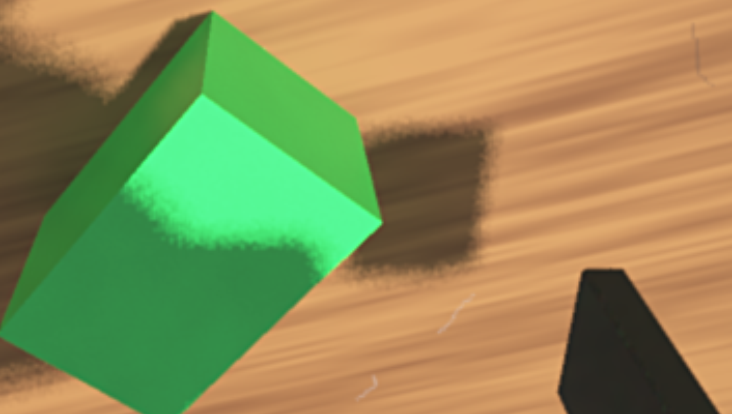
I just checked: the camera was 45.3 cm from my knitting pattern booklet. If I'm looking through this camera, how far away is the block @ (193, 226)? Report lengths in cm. 11.2
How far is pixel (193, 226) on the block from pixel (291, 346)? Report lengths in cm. 6.1
